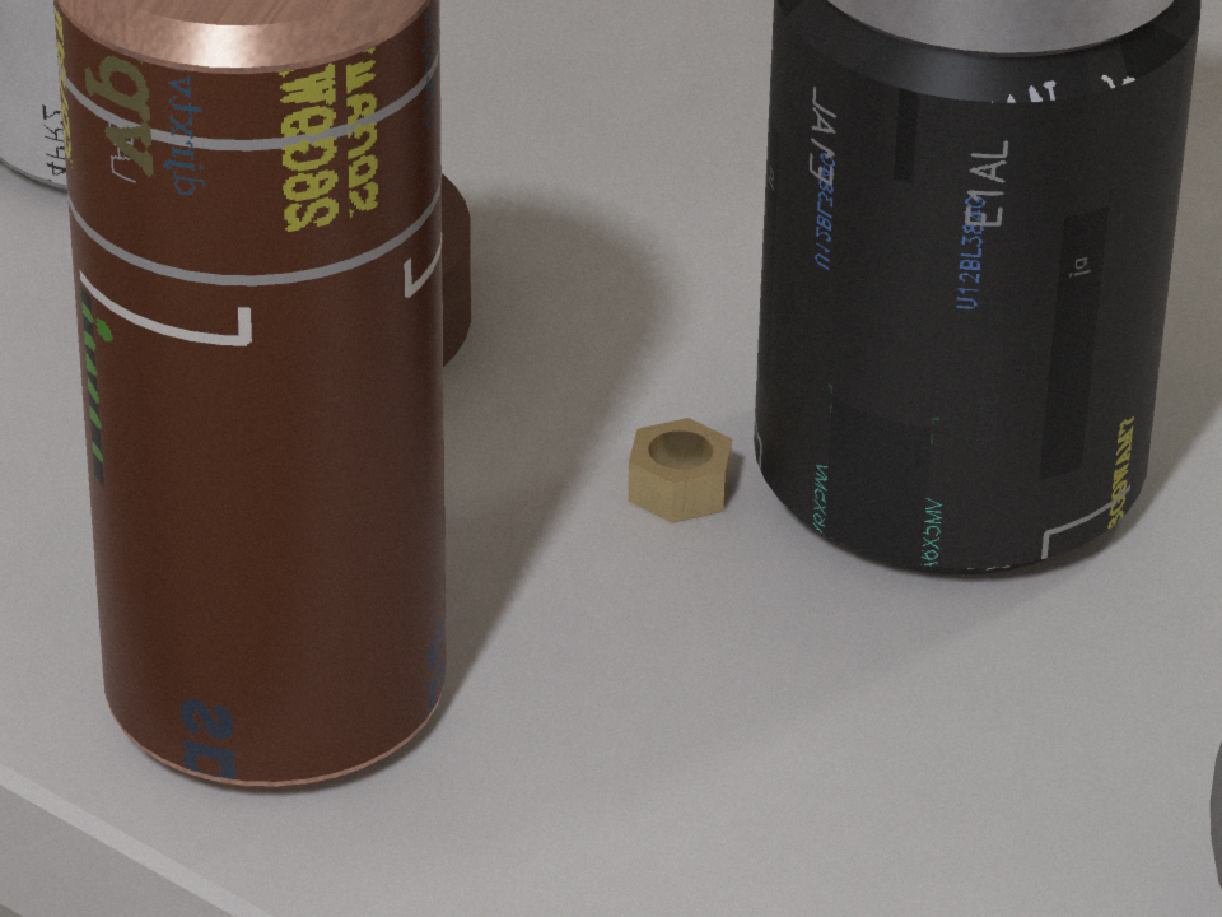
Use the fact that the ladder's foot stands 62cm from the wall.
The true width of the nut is 1.7cm.
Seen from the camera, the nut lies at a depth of 68.1cm.
